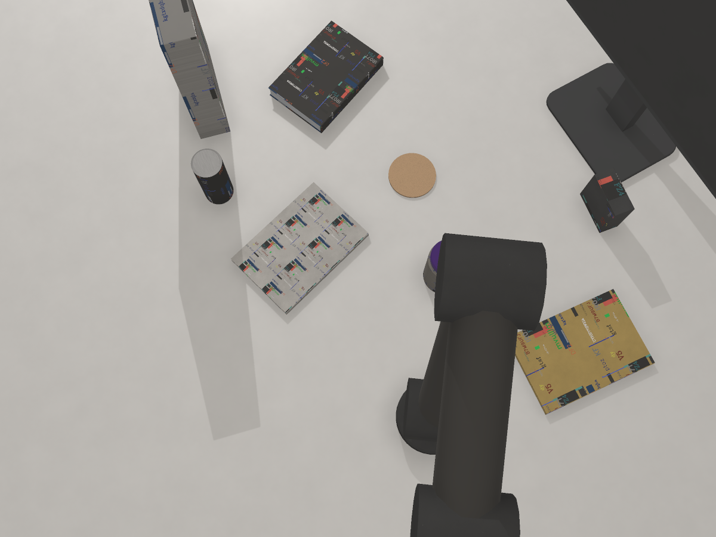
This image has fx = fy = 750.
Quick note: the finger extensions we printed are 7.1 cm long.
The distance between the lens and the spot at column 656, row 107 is 127.9 cm.
